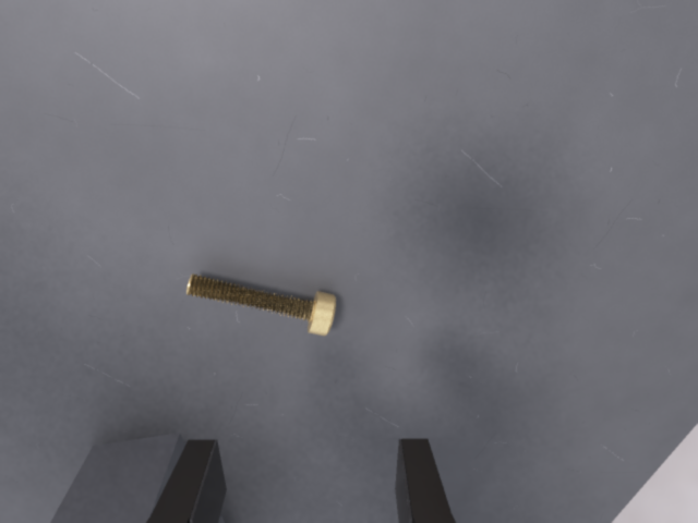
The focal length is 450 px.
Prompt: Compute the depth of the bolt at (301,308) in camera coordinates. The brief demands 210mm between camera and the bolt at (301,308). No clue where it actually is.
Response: 235mm

